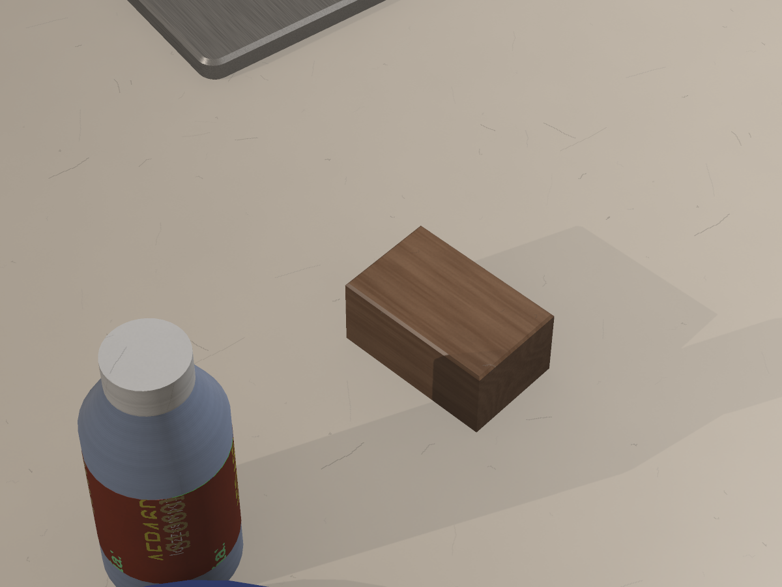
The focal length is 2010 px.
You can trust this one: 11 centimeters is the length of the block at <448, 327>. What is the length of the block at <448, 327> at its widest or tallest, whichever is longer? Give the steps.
True span = 11.0 cm, as given
There's nothing to calculate: the length is 11.0 cm.
